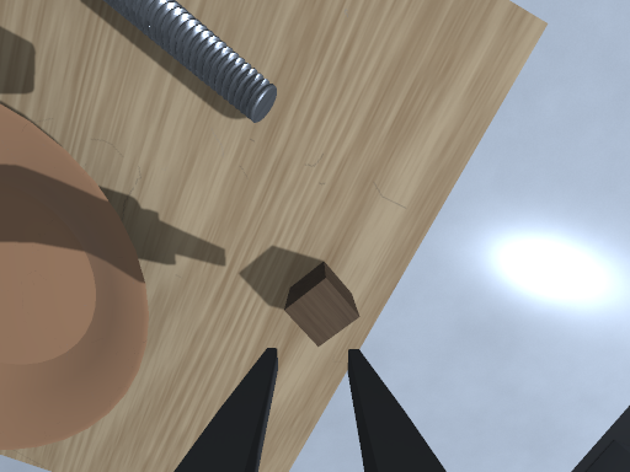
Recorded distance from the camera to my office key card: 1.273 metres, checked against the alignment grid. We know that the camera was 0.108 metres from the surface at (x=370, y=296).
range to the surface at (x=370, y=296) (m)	0.108
